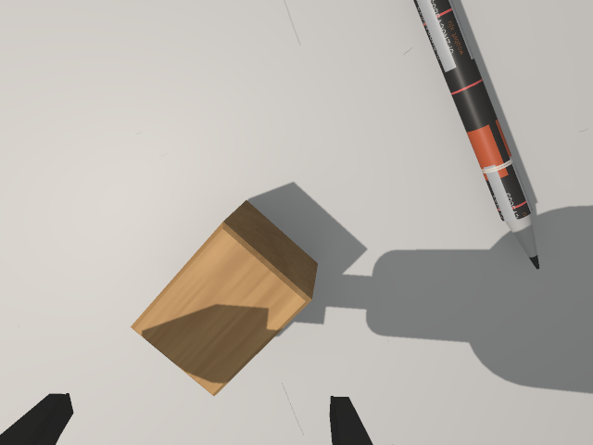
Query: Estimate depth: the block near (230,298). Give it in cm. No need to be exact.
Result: 14 centimetres
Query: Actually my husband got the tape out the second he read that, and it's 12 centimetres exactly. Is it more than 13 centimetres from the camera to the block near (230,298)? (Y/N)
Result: N
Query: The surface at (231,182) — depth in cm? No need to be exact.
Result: 14 centimetres
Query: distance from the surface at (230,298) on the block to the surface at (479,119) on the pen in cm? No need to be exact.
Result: 8 centimetres
